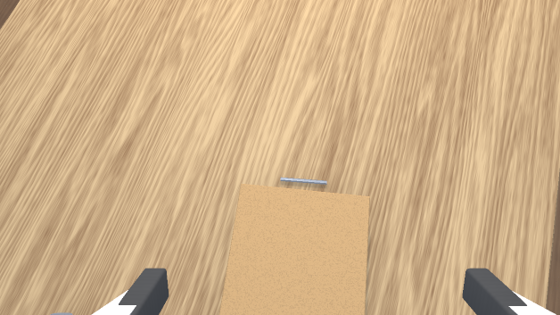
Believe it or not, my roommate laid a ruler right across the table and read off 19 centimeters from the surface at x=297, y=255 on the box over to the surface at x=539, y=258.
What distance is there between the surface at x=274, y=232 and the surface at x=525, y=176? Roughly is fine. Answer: 22 centimeters
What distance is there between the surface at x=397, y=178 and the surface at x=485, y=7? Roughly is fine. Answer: 20 centimeters
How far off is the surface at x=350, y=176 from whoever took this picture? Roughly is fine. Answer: 28 centimeters
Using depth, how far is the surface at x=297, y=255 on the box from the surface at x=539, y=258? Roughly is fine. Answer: 19 centimeters
